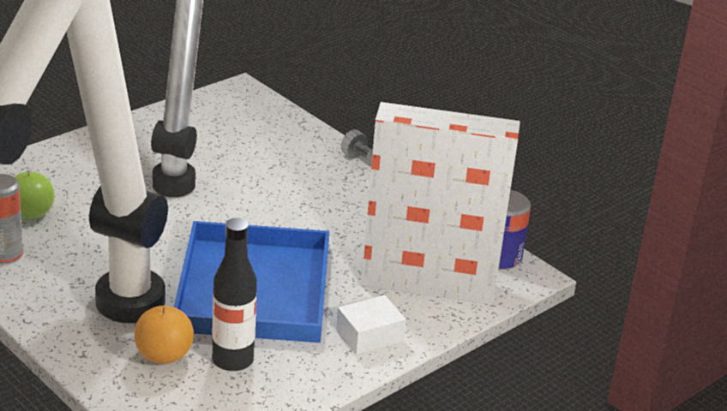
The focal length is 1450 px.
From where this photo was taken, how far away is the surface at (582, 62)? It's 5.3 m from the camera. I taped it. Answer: 5.3 m
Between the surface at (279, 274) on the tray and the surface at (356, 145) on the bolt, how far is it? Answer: 0.43 m
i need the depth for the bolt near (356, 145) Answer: 2.85 m
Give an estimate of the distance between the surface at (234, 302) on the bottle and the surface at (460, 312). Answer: 0.44 m
